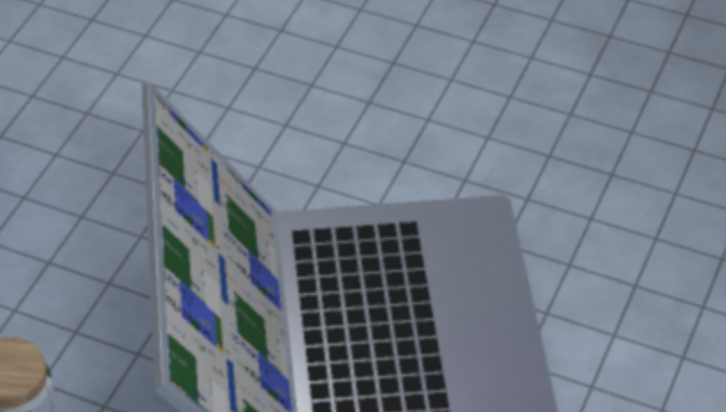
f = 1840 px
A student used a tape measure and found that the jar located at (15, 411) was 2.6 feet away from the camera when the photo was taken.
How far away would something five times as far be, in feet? 13 feet.
